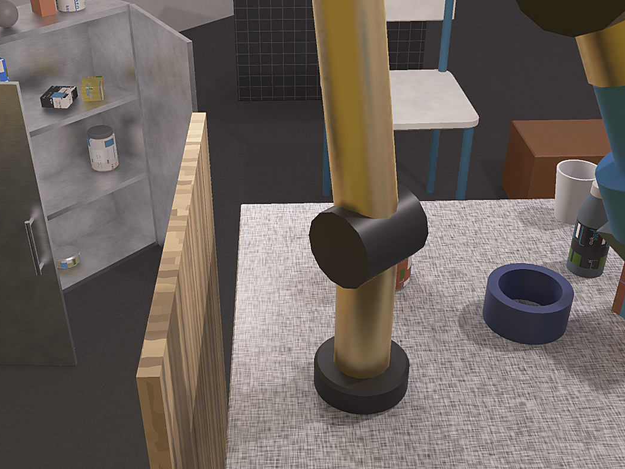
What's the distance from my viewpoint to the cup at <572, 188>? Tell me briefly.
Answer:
Roughly 110.7cm from the viewpoint.
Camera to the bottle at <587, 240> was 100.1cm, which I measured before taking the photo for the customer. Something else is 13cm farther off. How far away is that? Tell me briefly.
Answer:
Going by the figure you gave, it's 113.1cm.
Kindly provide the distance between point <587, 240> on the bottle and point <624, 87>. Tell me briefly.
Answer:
I get 59.8cm.
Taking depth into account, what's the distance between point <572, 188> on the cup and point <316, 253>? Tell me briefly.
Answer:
Straight line: 52.2cm.
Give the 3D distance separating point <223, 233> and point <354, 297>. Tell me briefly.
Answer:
182.3cm
